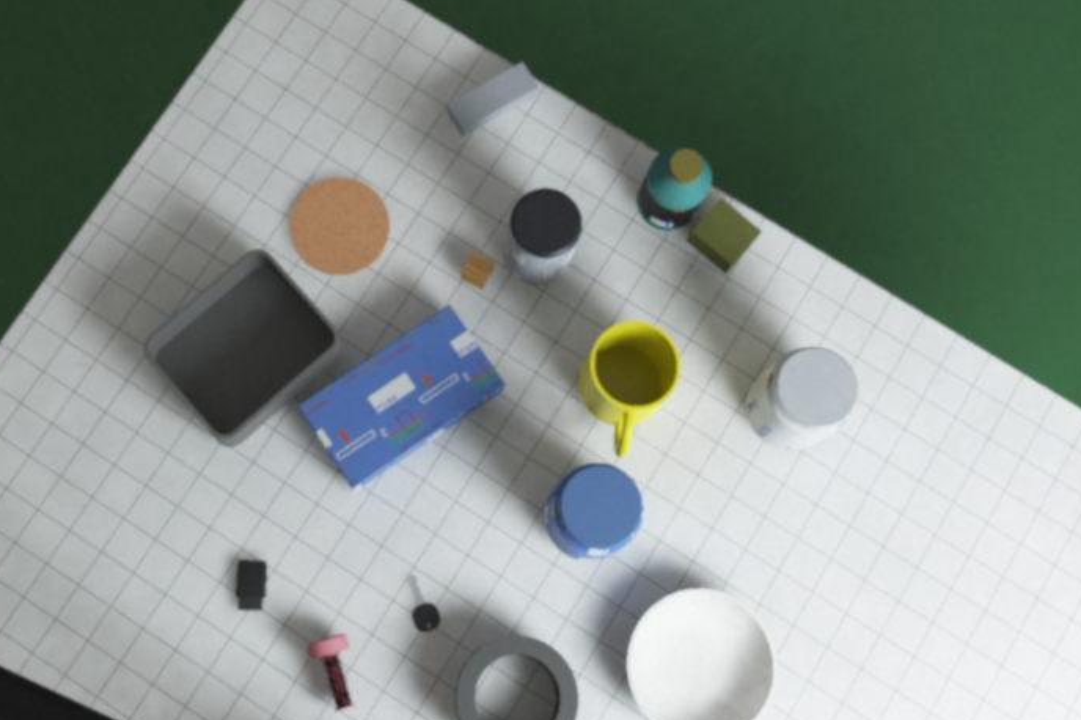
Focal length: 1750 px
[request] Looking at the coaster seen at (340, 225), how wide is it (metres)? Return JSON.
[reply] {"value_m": 0.1}
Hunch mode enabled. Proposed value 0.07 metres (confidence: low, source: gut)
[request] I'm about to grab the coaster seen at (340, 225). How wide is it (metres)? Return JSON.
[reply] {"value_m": 0.1}
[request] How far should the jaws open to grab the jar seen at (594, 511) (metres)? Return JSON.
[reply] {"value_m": 0.08}
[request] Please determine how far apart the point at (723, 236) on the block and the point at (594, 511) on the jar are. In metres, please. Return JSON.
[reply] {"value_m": 0.31}
